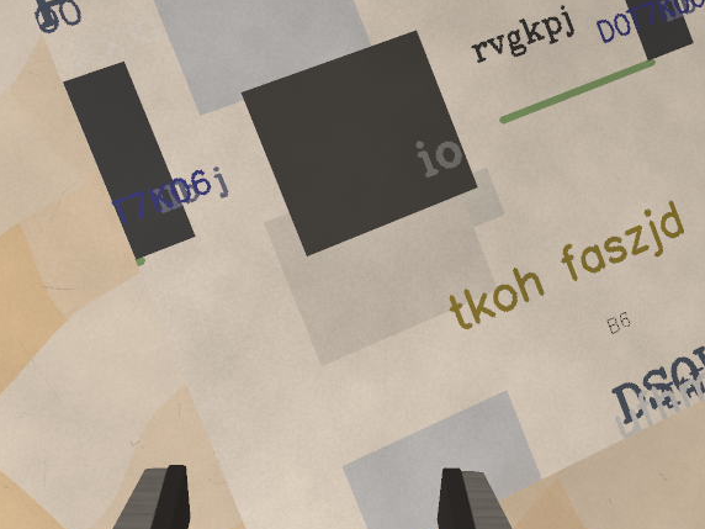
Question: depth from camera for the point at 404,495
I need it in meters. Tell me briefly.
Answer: I'd say 0.213 meters.

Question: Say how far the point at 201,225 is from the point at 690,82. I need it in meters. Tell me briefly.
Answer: roughly 0.158 meters

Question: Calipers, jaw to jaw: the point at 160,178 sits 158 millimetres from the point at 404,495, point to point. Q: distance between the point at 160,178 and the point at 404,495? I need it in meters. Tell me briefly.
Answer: I get 0.158 meters.

